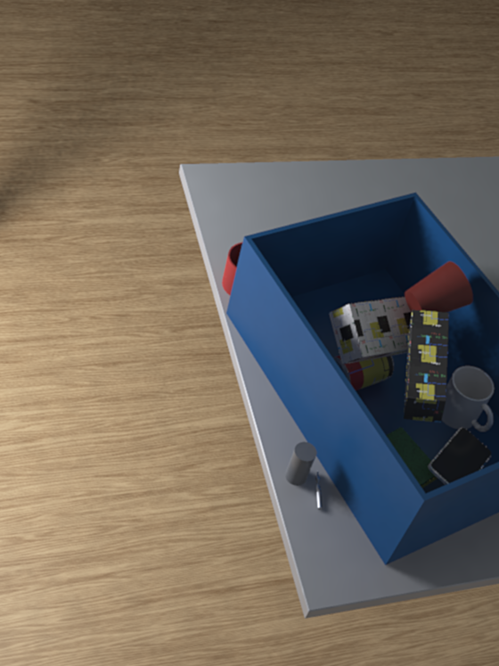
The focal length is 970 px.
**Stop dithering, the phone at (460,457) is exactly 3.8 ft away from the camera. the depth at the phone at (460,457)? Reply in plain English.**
3.8 ft, as you mentioned.

